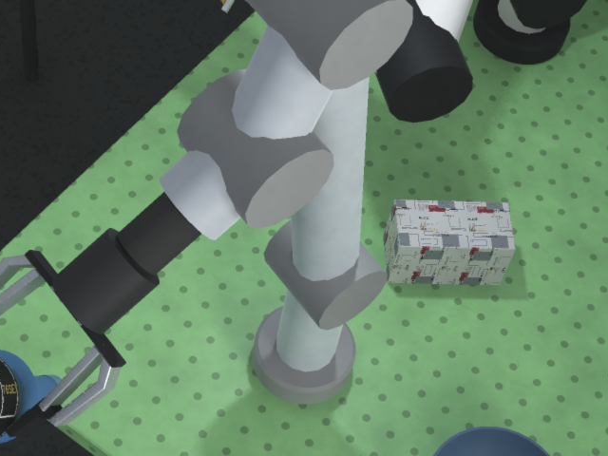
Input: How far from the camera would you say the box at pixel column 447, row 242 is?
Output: ~60.8 in.
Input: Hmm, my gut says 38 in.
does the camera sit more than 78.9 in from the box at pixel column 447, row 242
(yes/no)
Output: No.
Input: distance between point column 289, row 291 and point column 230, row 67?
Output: ~17.3 in.
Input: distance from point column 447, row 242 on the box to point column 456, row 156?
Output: ~7.7 in.
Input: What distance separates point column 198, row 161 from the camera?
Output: ~41.6 in.
